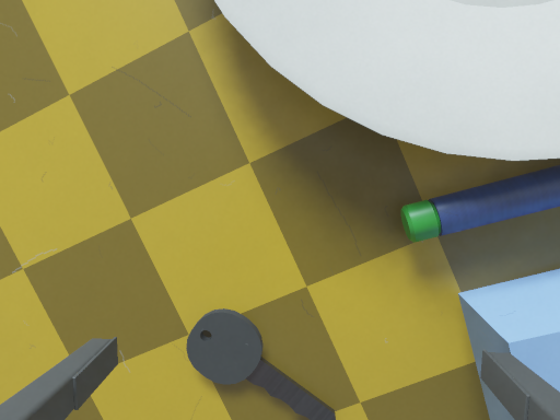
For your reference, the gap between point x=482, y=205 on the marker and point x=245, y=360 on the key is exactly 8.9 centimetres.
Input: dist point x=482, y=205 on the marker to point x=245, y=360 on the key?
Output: 8.9 centimetres.
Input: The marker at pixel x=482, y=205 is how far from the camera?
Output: Roughly 11.1 centimetres.
